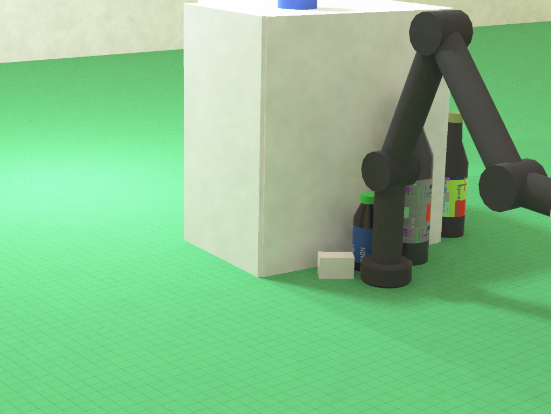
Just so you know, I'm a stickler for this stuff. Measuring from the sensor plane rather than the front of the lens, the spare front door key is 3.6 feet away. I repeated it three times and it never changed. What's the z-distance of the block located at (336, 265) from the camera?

5.9 feet

